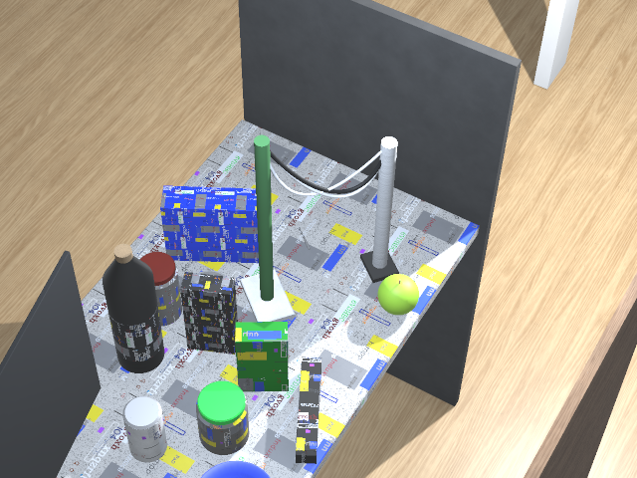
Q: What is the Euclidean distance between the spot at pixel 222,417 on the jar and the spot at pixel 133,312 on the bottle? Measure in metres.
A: 0.24 m
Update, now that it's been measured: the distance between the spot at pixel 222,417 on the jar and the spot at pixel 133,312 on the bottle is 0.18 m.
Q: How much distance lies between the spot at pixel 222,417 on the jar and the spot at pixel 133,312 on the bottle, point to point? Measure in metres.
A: 0.18 m, as you mentioned.
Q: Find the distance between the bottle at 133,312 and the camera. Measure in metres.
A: That's 1.65 m.
